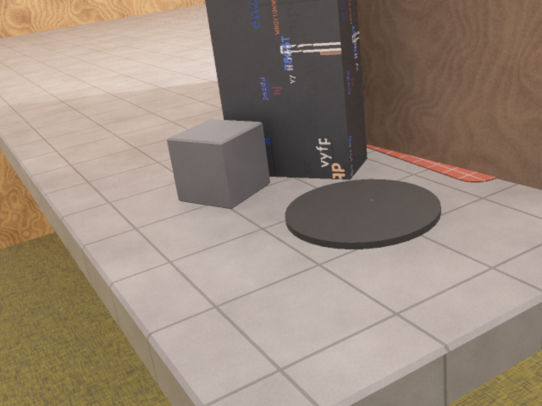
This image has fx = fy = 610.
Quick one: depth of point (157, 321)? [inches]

10.6 inches.

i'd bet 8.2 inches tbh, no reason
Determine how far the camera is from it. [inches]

10.6 inches.

